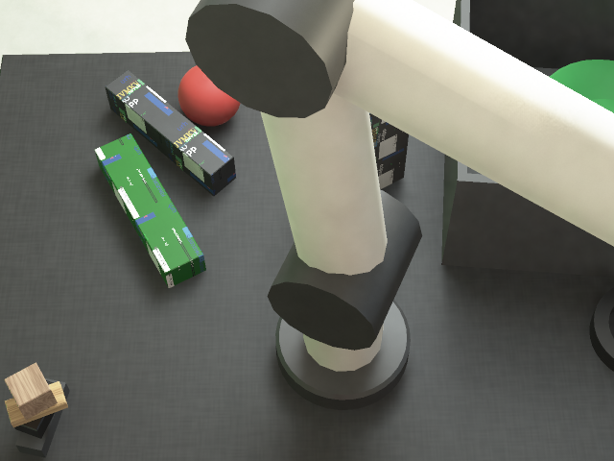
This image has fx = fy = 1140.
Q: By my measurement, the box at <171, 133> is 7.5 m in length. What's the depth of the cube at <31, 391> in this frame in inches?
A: About 43.4 in from the camera.
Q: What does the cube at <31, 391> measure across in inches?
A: I'd say 1.3 in.
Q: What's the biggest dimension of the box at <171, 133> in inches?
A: That 7.5 m doesn't fit this picture. I'd estimate 7.5 in.
